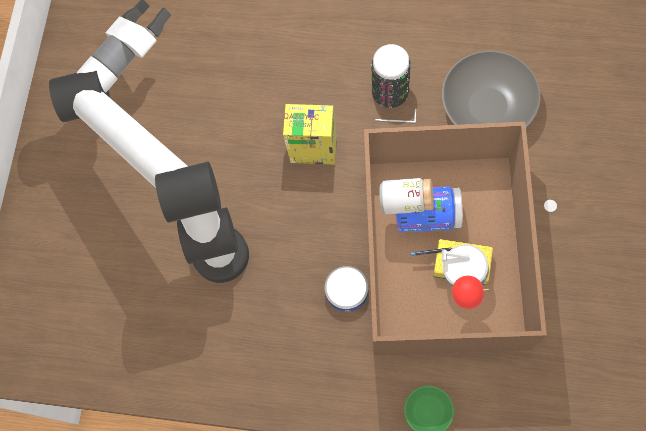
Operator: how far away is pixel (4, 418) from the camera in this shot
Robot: Maybe 247 cm.
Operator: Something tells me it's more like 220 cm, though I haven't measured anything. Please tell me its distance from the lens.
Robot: The camera is 247 cm from pixel (4, 418).
